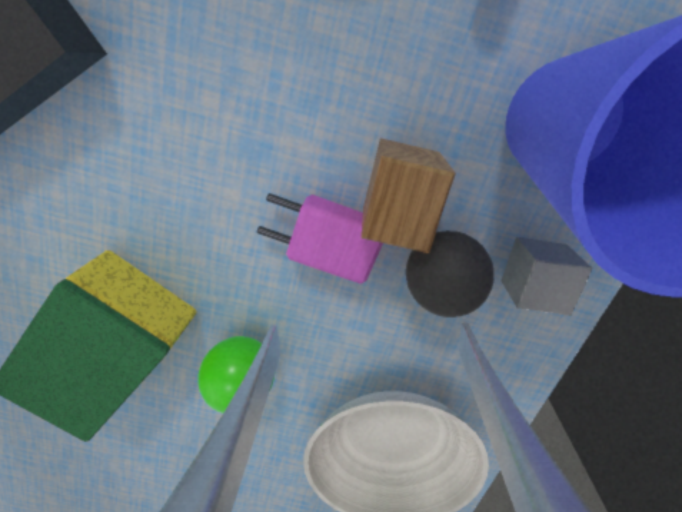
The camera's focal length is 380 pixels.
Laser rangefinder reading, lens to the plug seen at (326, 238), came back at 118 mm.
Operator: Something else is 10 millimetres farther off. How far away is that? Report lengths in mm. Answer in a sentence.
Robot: It works out to 128 millimetres.
